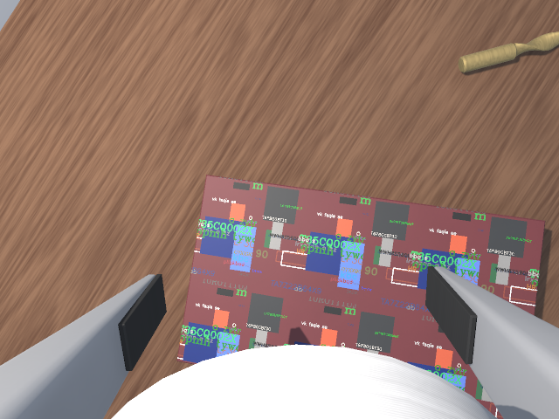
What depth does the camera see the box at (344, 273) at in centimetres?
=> The depth is 25.2 cm.
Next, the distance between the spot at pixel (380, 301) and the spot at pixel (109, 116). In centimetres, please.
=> About 24.4 cm.
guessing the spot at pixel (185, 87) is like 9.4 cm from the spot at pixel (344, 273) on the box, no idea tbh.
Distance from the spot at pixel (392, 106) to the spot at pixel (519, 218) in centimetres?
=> Somewhere around 11.2 cm.
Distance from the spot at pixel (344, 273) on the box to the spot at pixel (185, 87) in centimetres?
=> The distance is about 18.4 cm.
